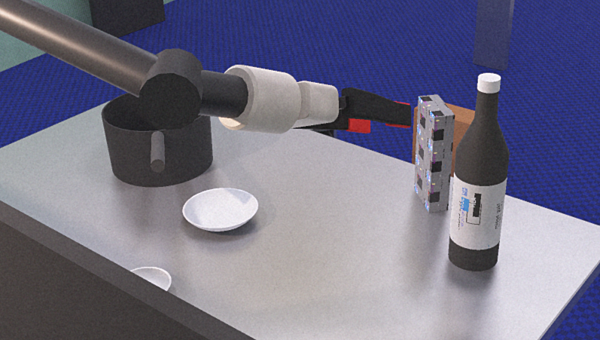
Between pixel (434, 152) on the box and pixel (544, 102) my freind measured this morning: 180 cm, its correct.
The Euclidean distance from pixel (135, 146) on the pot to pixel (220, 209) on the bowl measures 14 cm.
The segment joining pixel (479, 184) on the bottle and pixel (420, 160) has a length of 17 cm.
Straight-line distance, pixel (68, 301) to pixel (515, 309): 48 cm.
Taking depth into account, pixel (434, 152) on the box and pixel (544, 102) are 180 cm apart.
